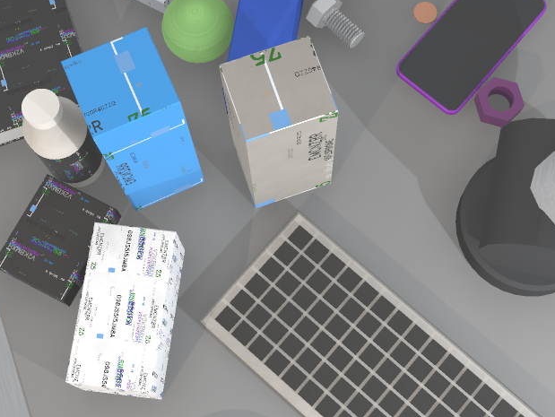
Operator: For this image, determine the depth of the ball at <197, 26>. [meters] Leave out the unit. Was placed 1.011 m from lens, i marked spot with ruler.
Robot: 1.011
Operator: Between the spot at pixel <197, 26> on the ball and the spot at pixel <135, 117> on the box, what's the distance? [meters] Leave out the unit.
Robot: 0.219
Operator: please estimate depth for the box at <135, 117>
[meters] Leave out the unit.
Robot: 0.821
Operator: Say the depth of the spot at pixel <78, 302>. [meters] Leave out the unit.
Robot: 1.016
